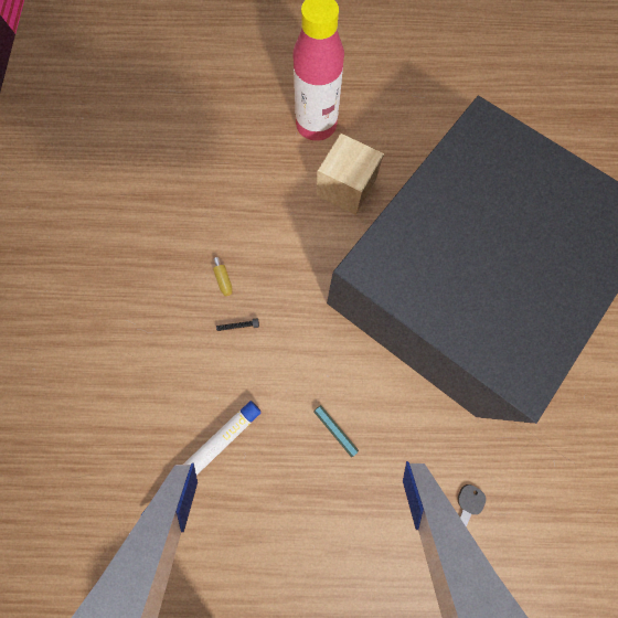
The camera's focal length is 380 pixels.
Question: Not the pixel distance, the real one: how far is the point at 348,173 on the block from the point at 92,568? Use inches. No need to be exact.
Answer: 16 in.

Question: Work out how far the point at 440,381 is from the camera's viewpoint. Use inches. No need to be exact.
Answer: 13 in.

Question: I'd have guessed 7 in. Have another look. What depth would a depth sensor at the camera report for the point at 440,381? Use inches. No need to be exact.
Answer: 13 in.

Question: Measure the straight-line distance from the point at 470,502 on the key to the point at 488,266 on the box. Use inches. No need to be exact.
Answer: 8 in.

